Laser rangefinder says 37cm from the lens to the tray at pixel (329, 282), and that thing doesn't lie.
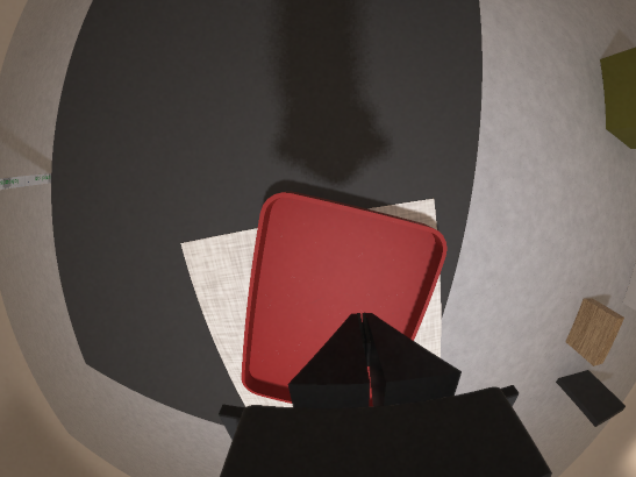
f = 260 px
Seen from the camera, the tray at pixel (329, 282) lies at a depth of 37cm.
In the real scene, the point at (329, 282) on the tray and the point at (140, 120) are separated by 41.4cm, point to point.
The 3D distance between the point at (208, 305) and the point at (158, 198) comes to 19.3cm.
